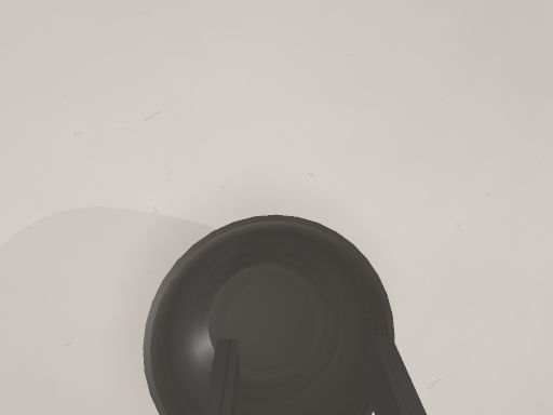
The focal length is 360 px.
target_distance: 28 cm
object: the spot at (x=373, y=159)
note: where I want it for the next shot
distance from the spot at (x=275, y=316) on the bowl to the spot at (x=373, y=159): 11 cm
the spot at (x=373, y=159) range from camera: 22.1 cm
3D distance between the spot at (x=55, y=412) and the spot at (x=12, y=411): 2 cm
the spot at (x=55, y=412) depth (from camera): 18.5 cm
